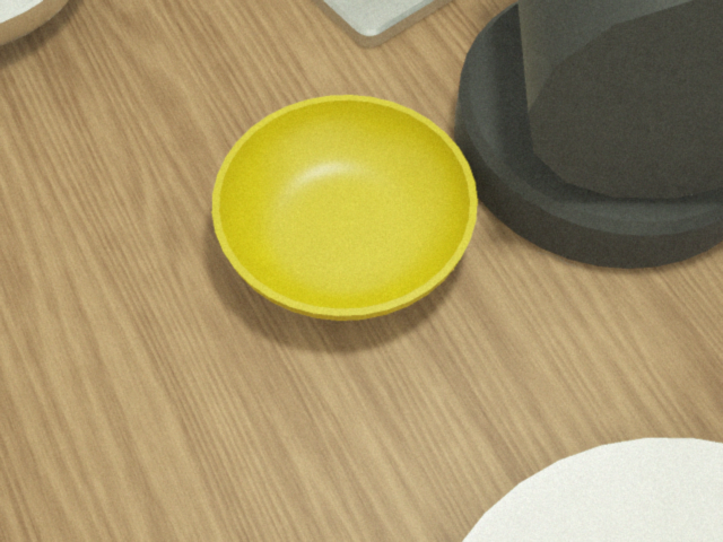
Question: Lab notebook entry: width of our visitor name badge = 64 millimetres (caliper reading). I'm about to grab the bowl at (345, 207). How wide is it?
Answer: 109 millimetres

